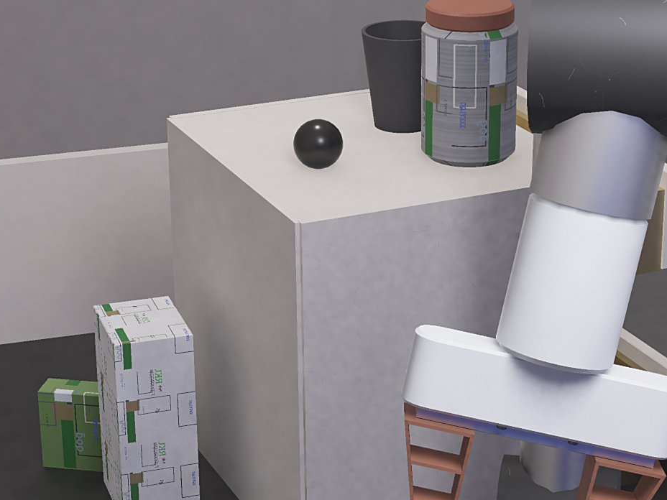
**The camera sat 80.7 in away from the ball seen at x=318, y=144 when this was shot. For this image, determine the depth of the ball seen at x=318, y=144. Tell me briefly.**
The ball seen at x=318, y=144 is at a depth of 80.7 in.

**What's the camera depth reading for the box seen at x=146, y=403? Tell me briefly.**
The distance from the camera to the box seen at x=146, y=403 is 83.8 in.

